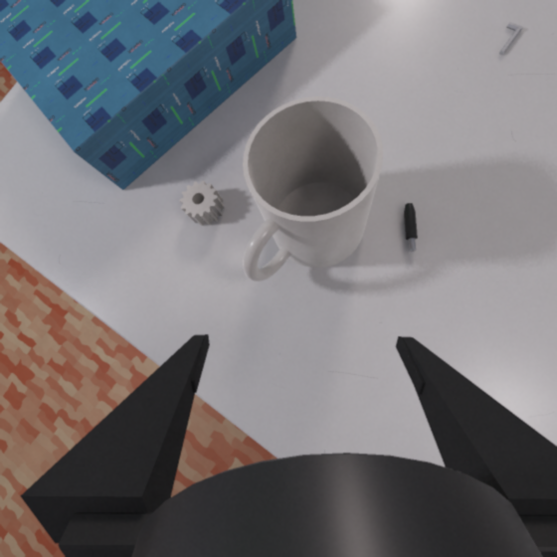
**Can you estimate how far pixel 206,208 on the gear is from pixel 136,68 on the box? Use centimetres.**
Approximately 13.1 cm.

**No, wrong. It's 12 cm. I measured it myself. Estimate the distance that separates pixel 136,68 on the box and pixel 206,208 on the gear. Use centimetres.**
It's 12 cm, as stated.

